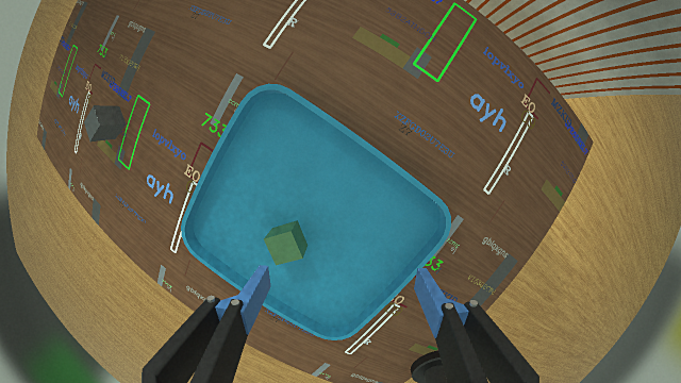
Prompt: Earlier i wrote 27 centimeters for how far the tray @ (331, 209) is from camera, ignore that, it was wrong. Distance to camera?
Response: 30.9 centimeters.

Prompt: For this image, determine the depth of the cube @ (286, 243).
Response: 28.2 centimeters.

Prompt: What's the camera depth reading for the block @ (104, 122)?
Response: 24.8 centimeters.

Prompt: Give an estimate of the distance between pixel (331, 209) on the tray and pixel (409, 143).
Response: 12.5 centimeters.

